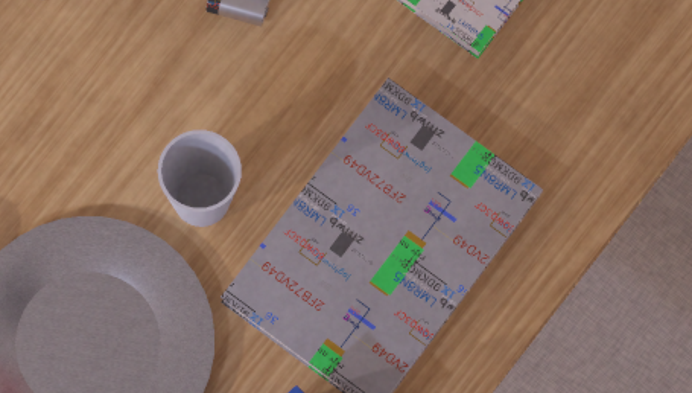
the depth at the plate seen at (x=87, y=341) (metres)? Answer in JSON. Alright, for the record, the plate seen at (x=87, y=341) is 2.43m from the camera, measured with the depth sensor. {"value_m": 2.43}
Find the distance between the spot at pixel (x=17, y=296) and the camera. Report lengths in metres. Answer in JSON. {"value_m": 2.43}
